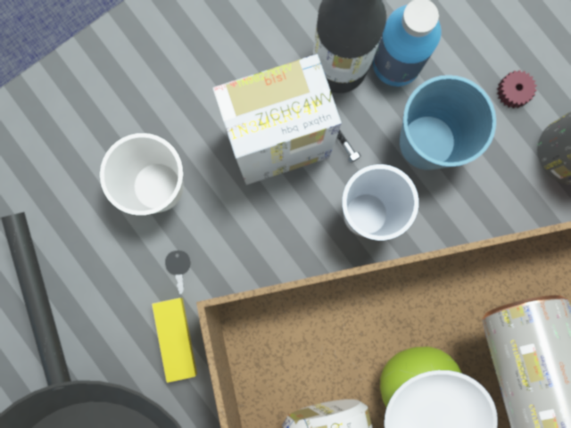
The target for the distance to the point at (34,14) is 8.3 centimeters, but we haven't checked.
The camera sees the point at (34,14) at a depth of 149 centimeters.
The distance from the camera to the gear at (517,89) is 74.3 centimeters.
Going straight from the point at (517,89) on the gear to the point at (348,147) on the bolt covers 19.1 centimeters.
